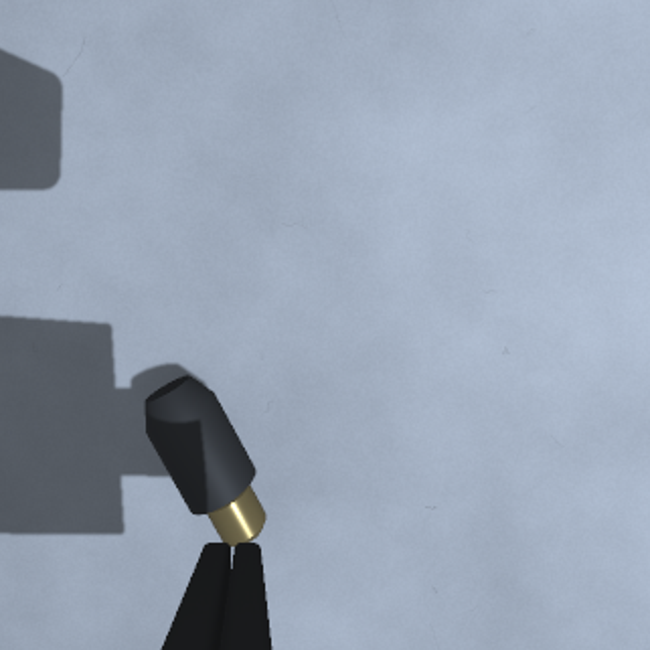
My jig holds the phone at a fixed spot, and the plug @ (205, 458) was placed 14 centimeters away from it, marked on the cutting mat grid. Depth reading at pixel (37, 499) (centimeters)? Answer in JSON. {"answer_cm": 16.4}
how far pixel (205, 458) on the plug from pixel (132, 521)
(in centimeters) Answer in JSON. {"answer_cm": 4.6}
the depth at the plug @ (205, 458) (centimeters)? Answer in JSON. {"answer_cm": 14}
